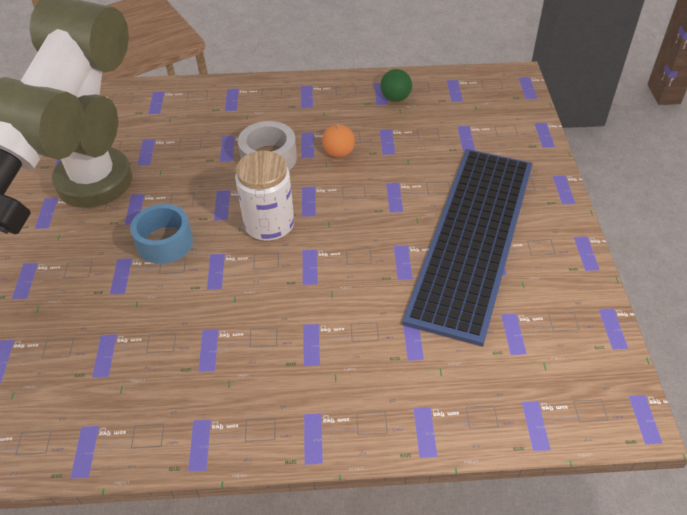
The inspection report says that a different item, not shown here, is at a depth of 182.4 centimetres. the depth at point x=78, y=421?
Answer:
103.7 centimetres
